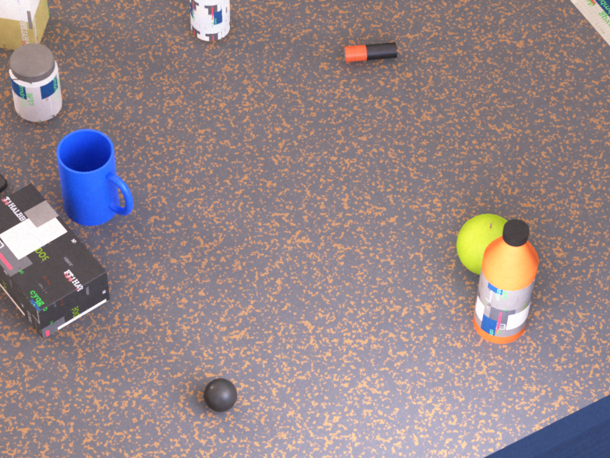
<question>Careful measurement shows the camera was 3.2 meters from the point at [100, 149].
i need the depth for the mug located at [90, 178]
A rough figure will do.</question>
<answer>about 3.1 meters</answer>
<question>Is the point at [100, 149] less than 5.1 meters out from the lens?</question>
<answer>yes</answer>
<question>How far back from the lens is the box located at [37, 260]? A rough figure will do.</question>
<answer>about 3.1 meters</answer>
